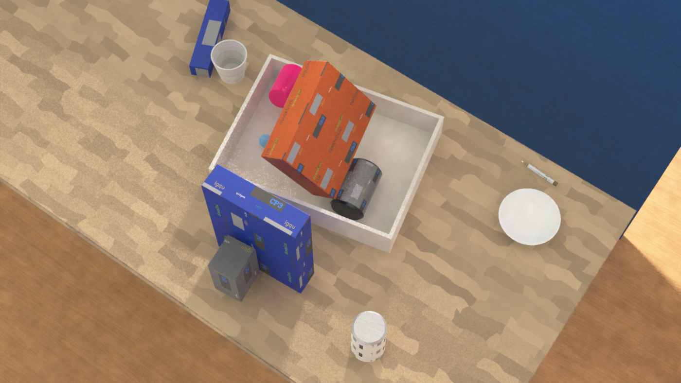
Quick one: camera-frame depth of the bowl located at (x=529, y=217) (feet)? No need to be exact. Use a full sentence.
The camera is separated from the bowl located at (x=529, y=217) by 7 feet.

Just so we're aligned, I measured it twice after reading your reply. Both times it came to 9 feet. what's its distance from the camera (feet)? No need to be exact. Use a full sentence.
The depth at the bowl located at (x=529, y=217) is 9 feet.

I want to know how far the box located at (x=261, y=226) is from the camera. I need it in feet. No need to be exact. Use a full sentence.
Seen from the camera, the box located at (x=261, y=226) lies at a depth of 8 feet.

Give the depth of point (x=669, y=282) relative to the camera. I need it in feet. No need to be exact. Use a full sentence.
Point (x=669, y=282) sits 13 feet from the camera.

